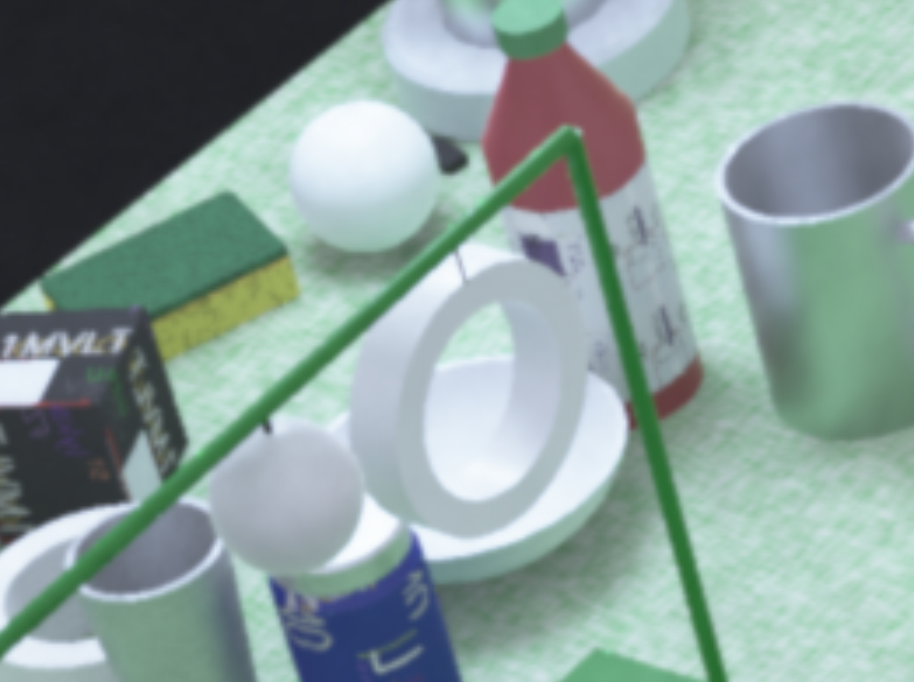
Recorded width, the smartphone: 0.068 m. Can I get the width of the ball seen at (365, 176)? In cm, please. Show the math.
Distance ≈ 289.8 cm
Edges: (292, 176), (435, 176)
Apparent size = 435 − 292 = 143 px
Focal length ≈ 6560 px
Actual size = distance × apparent size / focal length = 289.8 × 143 / 6560 = 6.3 cm
